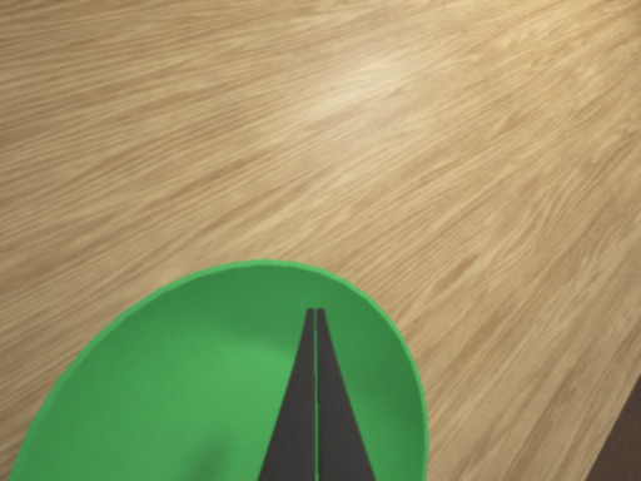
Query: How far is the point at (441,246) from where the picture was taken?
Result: 23.8 centimetres
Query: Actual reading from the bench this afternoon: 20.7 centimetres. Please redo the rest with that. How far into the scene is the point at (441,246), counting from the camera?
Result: 20.7 centimetres
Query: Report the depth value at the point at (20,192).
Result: 12.8 centimetres
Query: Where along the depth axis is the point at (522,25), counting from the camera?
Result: 28.7 centimetres
